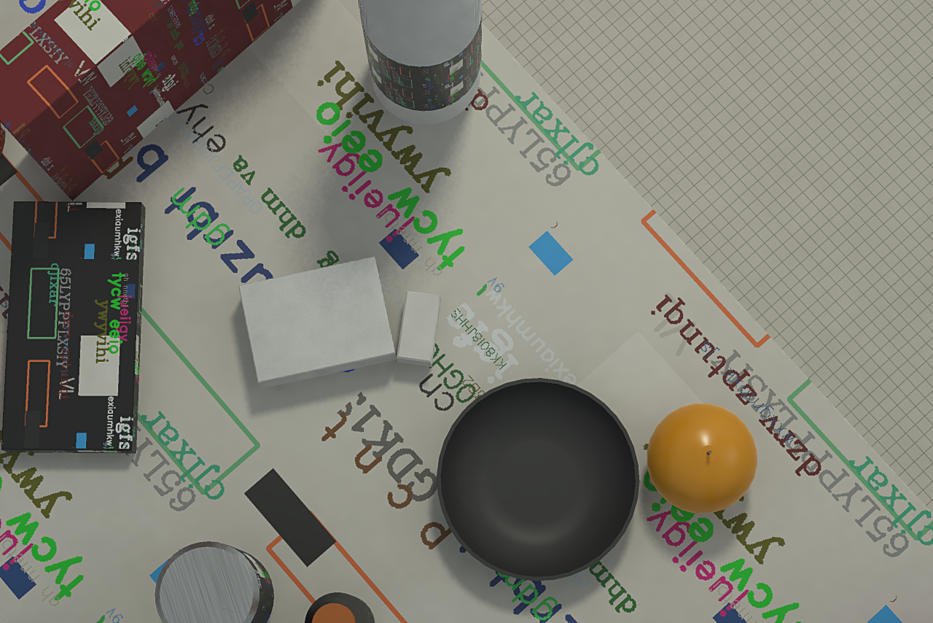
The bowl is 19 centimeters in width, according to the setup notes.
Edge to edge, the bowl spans 19 centimeters.
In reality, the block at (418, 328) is 3 centimeters wide.
